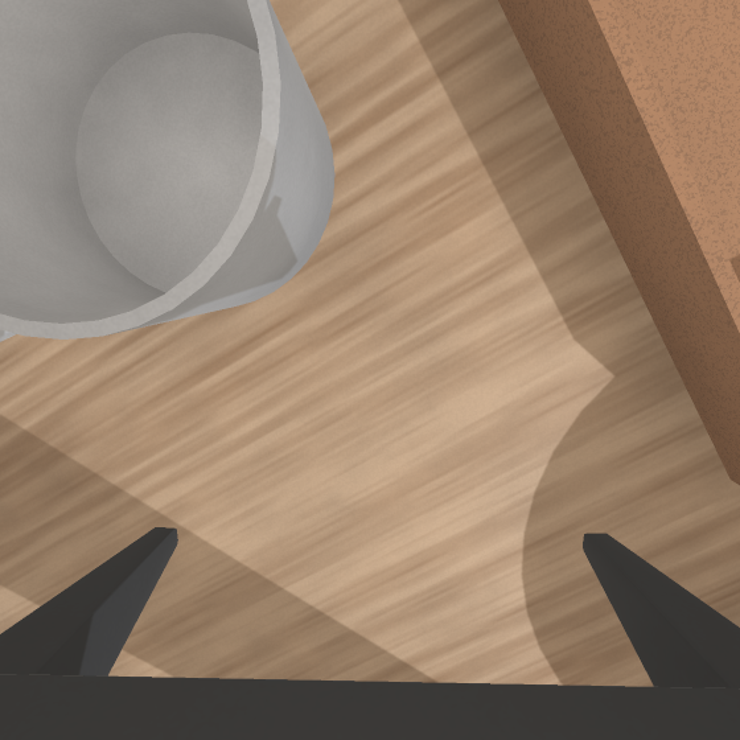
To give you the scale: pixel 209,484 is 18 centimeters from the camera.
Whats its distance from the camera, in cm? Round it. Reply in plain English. 18 centimeters, going by the figure you gave.
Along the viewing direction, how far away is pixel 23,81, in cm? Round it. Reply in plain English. 13 centimeters from the camera.
